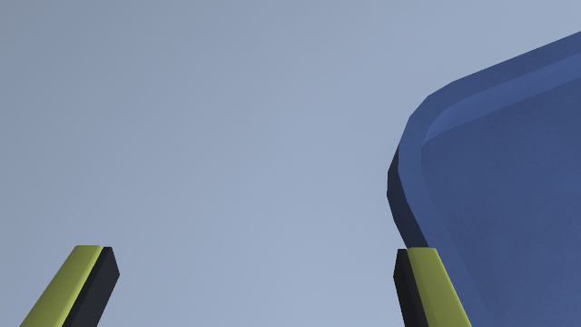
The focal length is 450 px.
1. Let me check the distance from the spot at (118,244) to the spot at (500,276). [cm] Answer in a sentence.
As the crow flies, the spot at (118,244) to the spot at (500,276) is 13 cm.
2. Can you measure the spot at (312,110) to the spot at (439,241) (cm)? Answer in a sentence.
The distance from the spot at (312,110) to the spot at (439,241) is 7.1 cm.
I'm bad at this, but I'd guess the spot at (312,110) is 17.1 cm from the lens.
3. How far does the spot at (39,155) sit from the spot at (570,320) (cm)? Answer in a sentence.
The segment joining the spot at (570,320) and the spot at (39,155) has a length of 19.5 cm.
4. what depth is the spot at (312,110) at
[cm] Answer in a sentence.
The z-distance from the camera to the spot at (312,110) is 17 cm.
